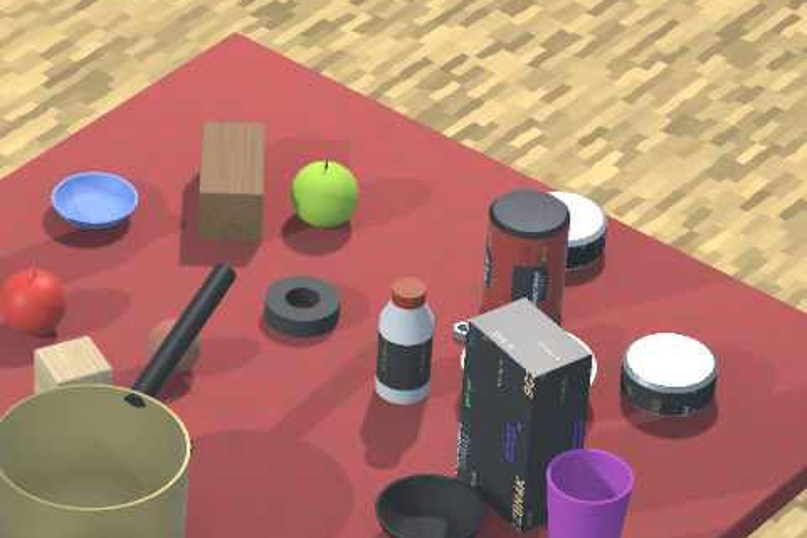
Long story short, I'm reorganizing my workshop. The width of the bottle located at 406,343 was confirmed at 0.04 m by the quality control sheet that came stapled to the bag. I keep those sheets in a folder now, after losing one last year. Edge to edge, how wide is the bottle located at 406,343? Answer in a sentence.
For the bottle located at 406,343, the width is 0.04 m.
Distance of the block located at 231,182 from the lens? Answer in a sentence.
The block located at 231,182 is at a depth of 3.39 m.
